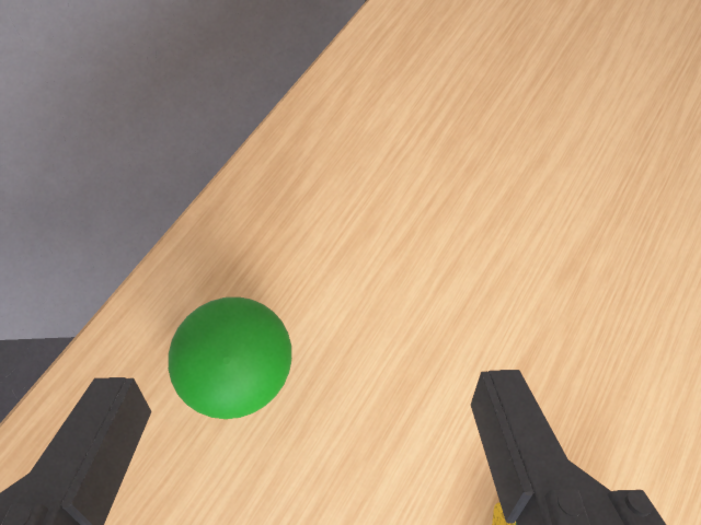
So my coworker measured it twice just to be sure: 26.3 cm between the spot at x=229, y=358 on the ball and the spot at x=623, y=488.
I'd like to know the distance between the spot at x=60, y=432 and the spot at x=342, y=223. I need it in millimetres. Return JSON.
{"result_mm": 171}

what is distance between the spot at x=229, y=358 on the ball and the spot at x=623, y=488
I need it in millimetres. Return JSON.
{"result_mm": 263}

